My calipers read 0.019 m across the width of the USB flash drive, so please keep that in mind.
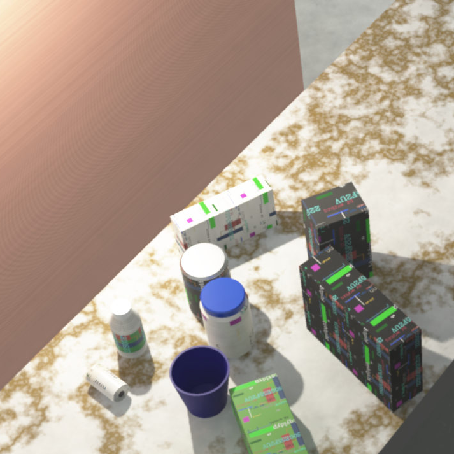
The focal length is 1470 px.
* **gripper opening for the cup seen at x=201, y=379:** 0.1 m
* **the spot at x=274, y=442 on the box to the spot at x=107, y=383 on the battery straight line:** 0.3 m
